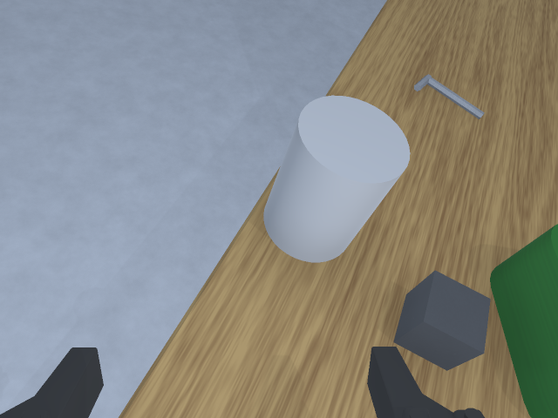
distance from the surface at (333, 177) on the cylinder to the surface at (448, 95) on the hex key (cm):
22.7
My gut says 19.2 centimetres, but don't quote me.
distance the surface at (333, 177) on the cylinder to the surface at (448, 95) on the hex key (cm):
22.7
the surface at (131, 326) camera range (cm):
90.8
